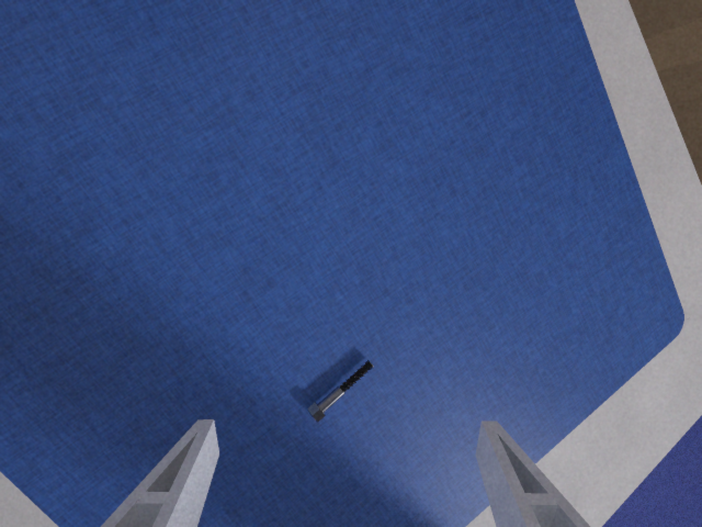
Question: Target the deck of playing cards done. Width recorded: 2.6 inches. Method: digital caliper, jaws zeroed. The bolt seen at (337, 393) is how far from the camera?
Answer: ~9.4 inches

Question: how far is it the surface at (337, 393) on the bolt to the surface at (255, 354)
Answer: ~2 inches

